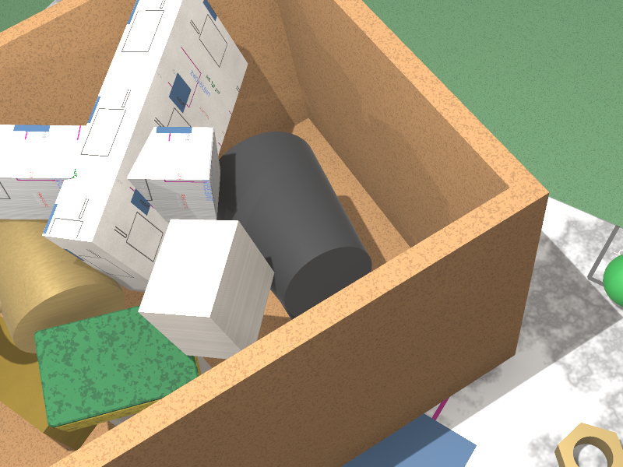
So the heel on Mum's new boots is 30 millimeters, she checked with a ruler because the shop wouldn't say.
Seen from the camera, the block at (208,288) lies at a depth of 367 millimeters.
